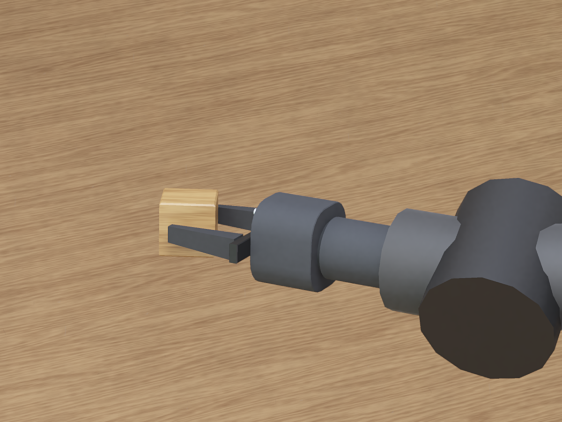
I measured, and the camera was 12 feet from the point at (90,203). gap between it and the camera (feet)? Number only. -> 12
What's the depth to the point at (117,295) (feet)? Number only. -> 11.5
